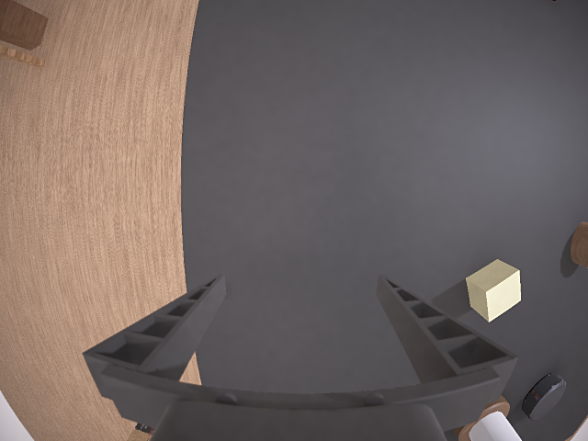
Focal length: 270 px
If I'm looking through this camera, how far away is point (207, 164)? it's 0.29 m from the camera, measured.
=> That's 0.29 m.
